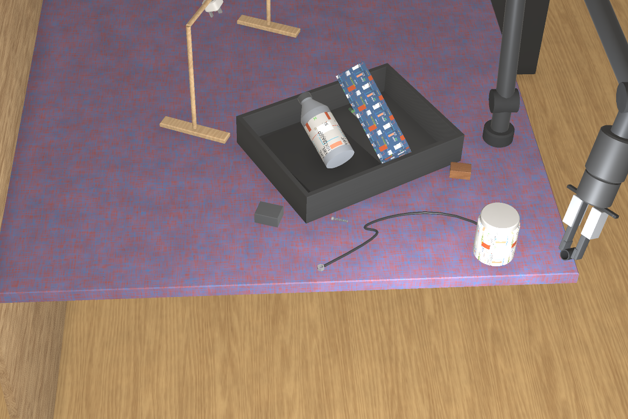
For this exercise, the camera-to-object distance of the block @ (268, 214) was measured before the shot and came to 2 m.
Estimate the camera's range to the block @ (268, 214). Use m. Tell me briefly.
2 m, as you mentioned.
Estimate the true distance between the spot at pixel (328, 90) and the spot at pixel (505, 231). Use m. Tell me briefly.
It comes to 0.51 m.
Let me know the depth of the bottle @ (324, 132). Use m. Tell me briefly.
The camera is 2.05 m from the bottle @ (324, 132).
